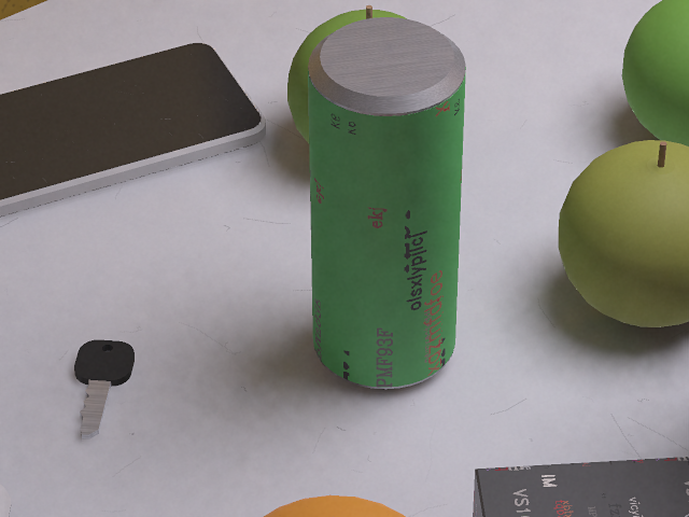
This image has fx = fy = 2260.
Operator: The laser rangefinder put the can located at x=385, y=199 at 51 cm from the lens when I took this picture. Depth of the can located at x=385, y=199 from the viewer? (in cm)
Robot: 51 cm
